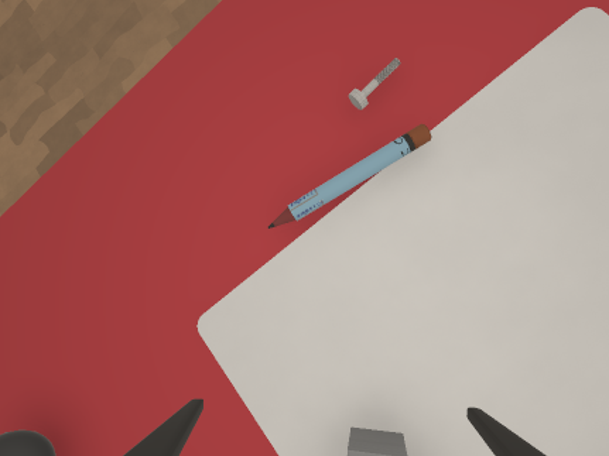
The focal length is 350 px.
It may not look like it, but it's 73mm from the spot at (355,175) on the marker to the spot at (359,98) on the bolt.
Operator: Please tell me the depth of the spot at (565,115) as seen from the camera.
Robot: 306mm.
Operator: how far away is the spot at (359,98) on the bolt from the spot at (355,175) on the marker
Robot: 73mm.
